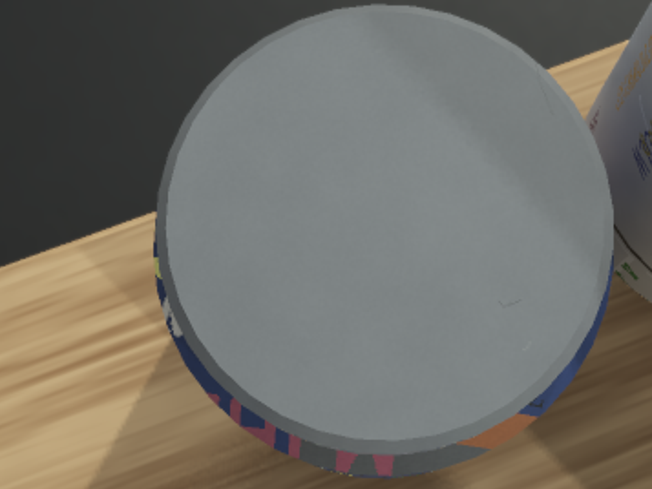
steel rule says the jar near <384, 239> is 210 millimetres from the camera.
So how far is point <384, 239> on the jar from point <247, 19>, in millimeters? 830 millimetres
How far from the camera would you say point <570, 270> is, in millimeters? 208 millimetres
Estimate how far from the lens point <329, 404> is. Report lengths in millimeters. 206 millimetres
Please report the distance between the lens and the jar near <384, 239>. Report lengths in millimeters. 210 millimetres
